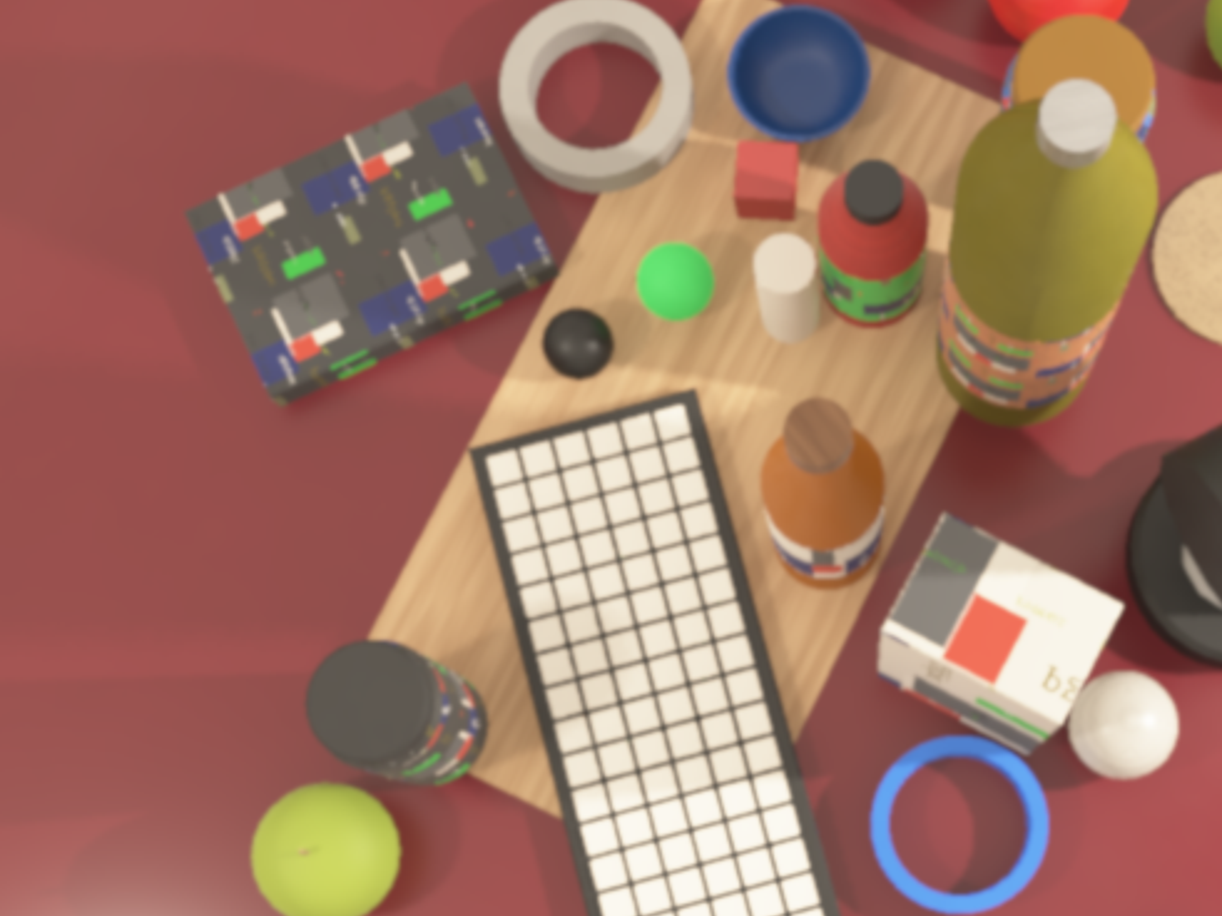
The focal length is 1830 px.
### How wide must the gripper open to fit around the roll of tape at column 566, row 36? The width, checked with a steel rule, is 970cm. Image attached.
Roughly 11cm. The 970cm figure must have the wrong number or unit.

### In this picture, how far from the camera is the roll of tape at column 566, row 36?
104cm.

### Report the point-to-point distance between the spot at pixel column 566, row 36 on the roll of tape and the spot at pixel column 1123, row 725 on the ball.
50cm.

